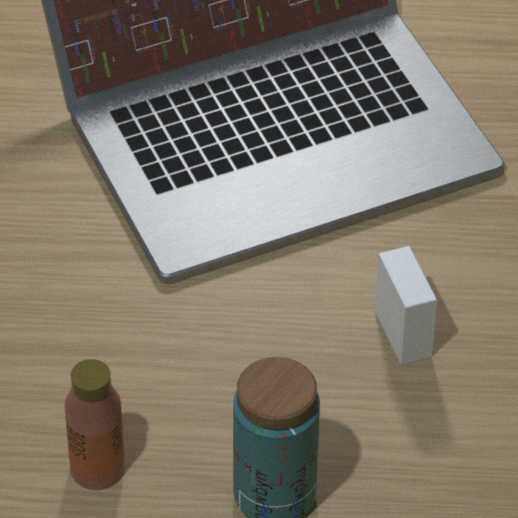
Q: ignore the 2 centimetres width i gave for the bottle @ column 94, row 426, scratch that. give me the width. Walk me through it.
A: Depth ≈ 177.0 cm
Edge pixels: (66, 426), (122, 422)
Span in the image = sqrt((122 - 66)^2 + (426 - 422)^2) = 56 px
Focal length ≈ 2330 px
Real span = depth * span in the image / focal length = 177.0 * 56 / 2330 = 4.3 cm
